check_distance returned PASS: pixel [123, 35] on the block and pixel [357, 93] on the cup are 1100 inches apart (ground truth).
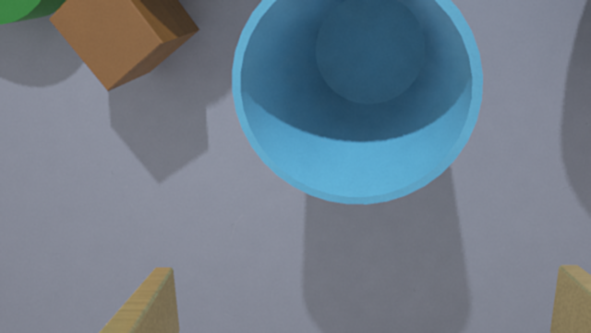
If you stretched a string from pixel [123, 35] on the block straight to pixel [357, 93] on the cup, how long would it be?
That 1100 inches doesn't fit this picture. I'd estimate 4.4 inches.
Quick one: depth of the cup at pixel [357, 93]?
roughly 8.7 inches
